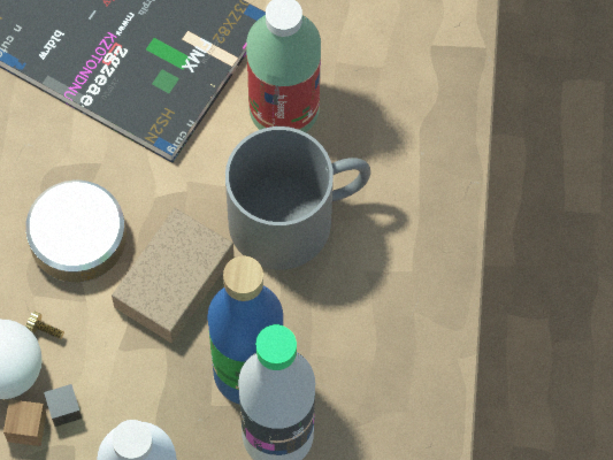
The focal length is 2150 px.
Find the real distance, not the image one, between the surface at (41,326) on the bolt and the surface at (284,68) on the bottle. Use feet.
1 ft
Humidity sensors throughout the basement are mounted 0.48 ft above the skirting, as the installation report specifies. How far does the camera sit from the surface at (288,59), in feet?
5.8 ft
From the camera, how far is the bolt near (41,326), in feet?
6 ft
